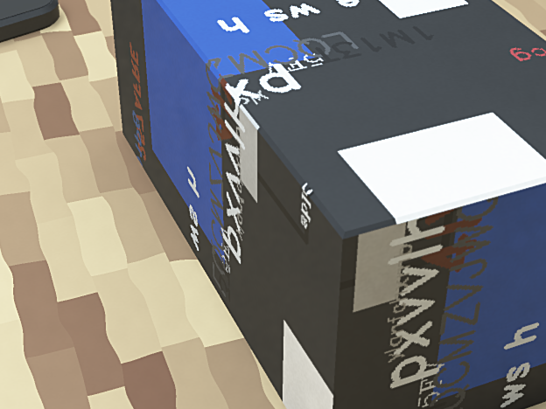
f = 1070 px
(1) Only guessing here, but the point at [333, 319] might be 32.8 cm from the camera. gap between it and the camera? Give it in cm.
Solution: Close to 19.5 cm.
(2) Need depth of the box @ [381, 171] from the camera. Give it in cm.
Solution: It's roughly 19.7 cm from the lens.
